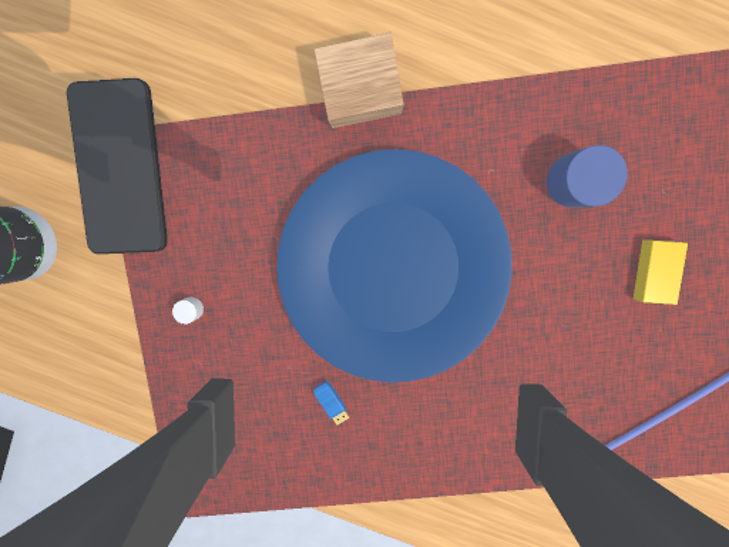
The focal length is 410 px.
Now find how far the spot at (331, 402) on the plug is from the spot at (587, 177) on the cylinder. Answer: 0.291 m
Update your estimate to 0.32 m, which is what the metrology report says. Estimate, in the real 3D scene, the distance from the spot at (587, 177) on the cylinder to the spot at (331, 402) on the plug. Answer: 0.32 m
